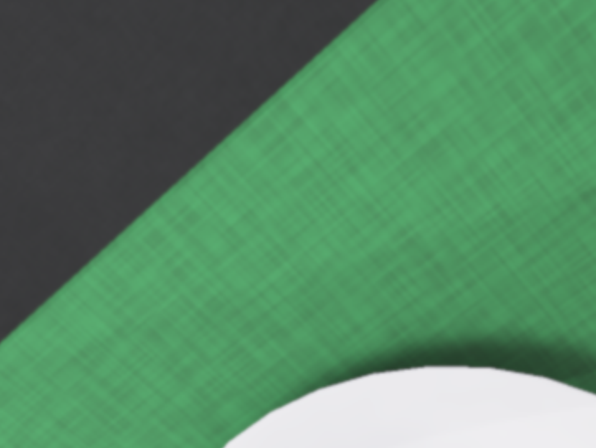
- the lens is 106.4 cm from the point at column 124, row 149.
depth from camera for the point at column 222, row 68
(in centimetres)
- 99.8 cm
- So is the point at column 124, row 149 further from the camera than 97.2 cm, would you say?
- Yep
